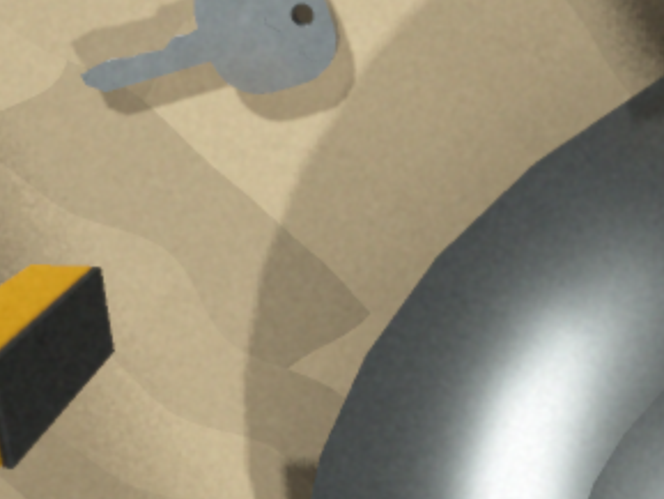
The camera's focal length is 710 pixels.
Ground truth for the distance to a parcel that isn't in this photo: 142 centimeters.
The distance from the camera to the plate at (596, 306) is 12 centimeters.
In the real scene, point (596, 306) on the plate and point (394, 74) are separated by 6 centimeters, point to point.
